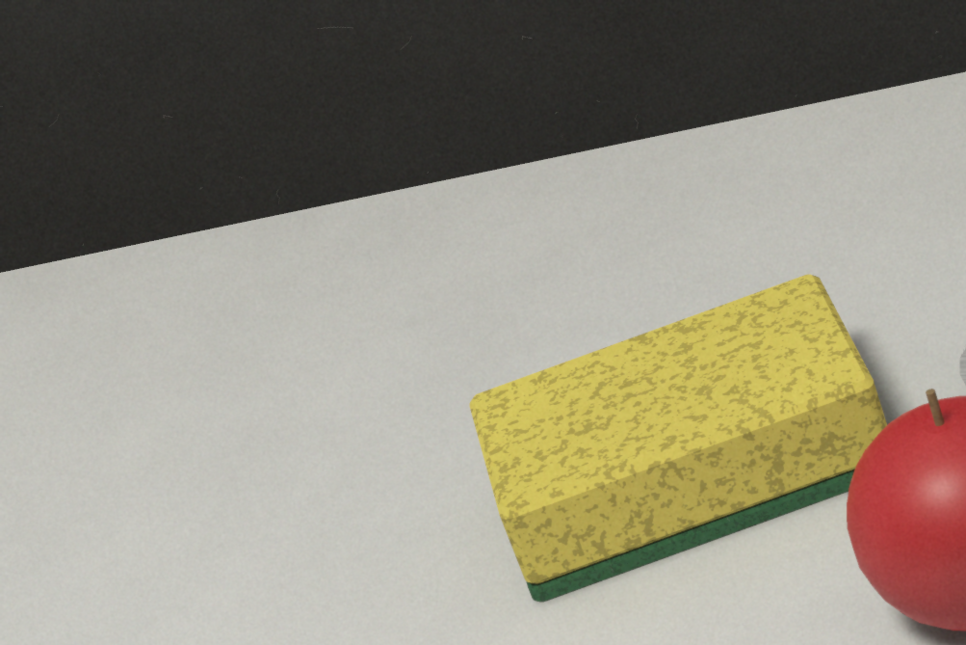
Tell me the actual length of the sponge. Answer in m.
0.113 meters
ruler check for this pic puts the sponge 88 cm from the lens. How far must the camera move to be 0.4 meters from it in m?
0.48 meters
